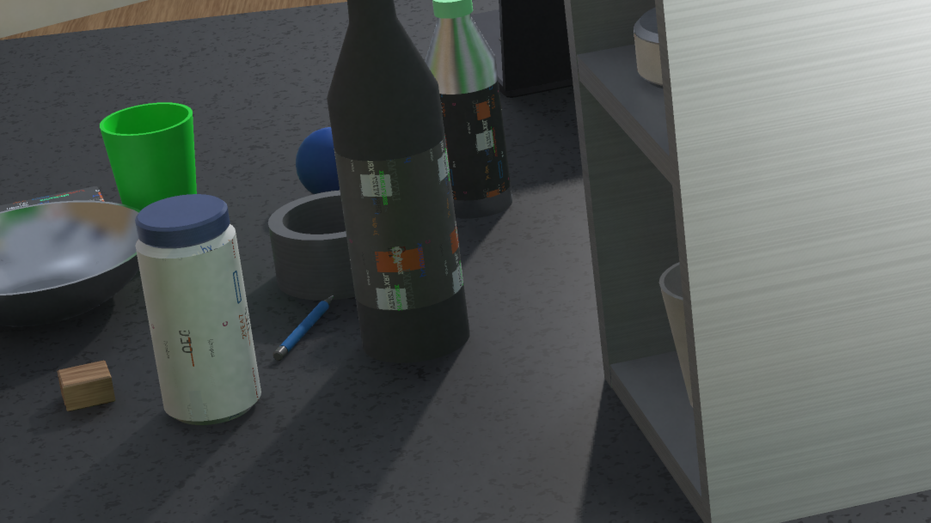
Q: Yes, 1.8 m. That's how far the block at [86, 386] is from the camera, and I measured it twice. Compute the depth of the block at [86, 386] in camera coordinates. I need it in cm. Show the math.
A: Depth: about 180.0 cm (given)
There's nothing to calculate: the depth is 180.0 cm.
